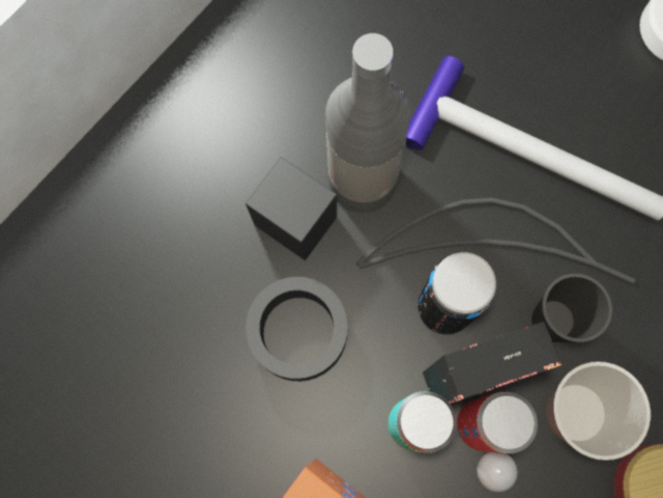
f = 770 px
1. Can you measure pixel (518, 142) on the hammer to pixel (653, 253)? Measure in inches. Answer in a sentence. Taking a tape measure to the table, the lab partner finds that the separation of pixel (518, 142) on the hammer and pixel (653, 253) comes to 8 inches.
Measured in 3D, the distance from pixel (518, 142) on the hammer to pixel (653, 253) is 8 inches.
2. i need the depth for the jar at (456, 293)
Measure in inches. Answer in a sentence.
Along the camera's viewing axis, the jar at (456, 293) is 29.4 inches out.
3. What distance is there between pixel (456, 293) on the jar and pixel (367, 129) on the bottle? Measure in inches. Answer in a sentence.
The straight-line distance between pixel (456, 293) on the jar and pixel (367, 129) on the bottle is 7.1 inches.
